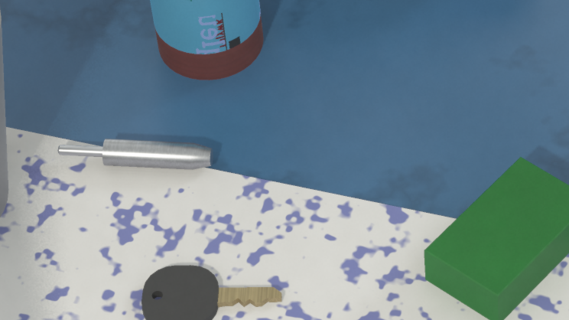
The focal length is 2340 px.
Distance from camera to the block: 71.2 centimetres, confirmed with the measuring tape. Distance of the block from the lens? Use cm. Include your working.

Depth = 71.2 cm (your figure)
Answer: 71.2 cm
